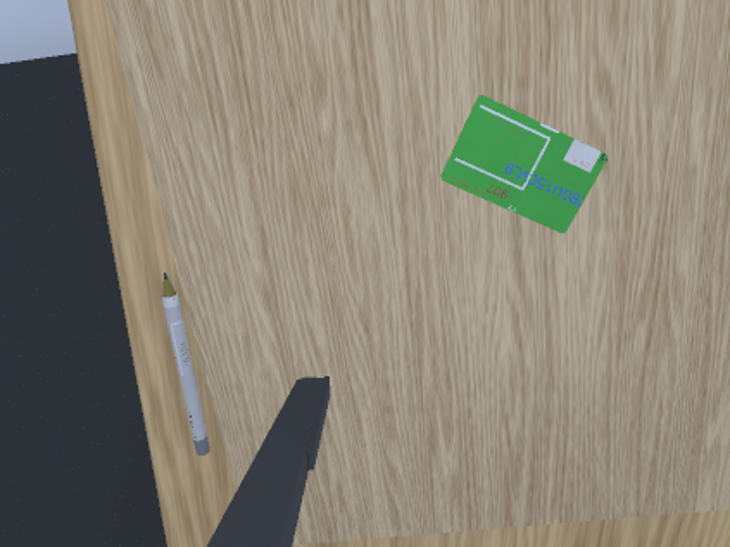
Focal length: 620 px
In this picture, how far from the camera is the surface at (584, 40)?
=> I'd say 334 millimetres.
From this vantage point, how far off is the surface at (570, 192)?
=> Around 366 millimetres.
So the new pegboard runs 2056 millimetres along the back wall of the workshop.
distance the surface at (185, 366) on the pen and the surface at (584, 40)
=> Approximately 316 millimetres.
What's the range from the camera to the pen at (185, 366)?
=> 422 millimetres or so.
